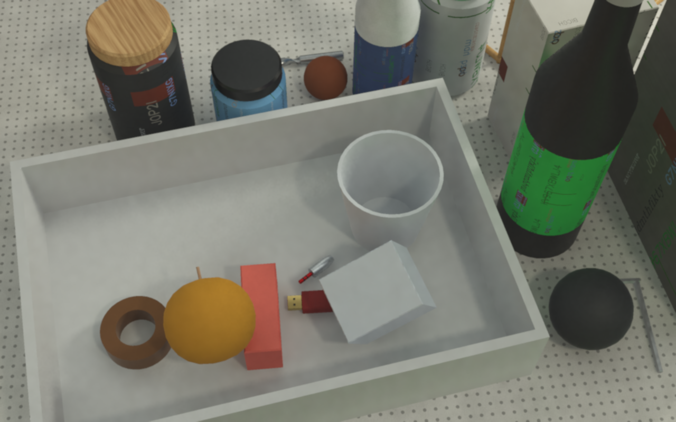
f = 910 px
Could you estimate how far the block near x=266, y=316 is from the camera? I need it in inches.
28.5 inches
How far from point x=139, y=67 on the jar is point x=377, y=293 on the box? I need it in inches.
10.6 inches
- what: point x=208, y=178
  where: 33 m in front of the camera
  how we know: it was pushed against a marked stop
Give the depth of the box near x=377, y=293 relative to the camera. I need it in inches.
27.6 inches
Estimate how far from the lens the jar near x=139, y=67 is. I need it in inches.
29.2 inches
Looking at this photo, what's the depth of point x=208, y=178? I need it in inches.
That 33 m doesn't fit this picture. I'd estimate 32.8 inches.
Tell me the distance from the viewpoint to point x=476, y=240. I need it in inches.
30.9 inches
